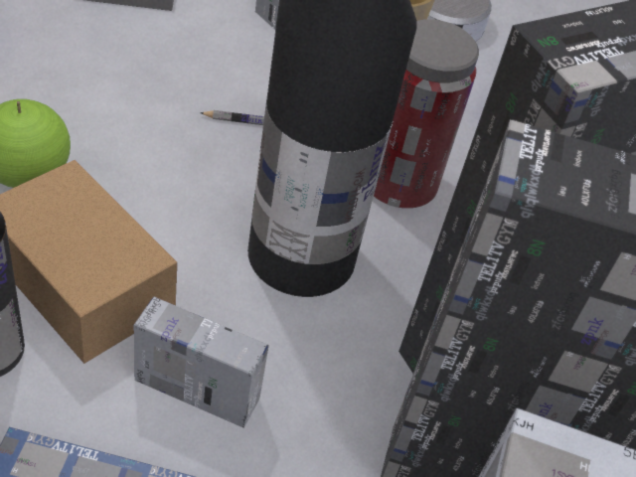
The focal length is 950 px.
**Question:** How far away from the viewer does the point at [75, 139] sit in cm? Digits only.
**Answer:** 81.8

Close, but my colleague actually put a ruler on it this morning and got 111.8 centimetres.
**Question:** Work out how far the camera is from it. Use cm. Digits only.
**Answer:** 111.8

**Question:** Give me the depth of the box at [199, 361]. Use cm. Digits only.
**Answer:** 84.4

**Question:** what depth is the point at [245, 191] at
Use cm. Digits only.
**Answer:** 110

